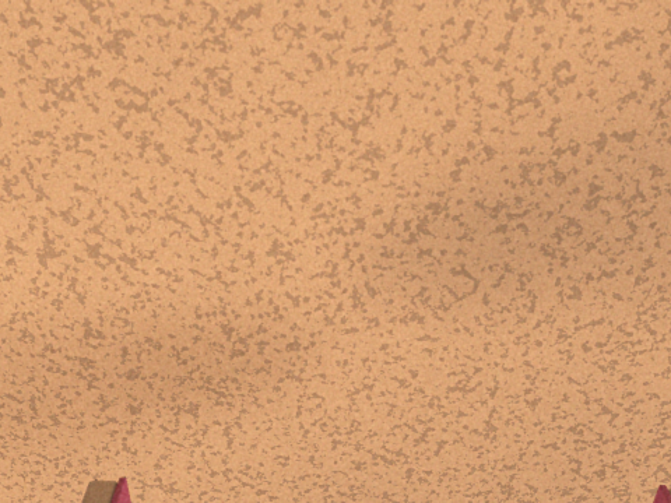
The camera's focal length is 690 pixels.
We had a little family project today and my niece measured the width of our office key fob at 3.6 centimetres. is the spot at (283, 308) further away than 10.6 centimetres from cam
Yep.

